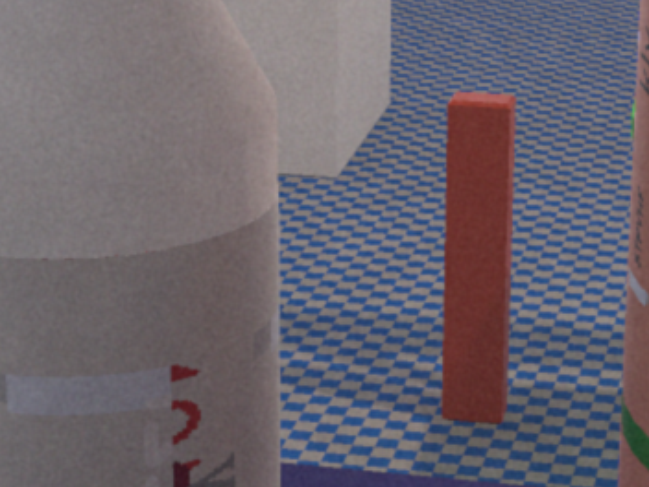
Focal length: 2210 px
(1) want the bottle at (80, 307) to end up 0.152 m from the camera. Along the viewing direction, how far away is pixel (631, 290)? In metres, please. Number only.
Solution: 0.262
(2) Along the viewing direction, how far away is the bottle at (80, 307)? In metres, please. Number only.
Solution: 0.266
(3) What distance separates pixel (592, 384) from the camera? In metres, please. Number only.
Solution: 2.41
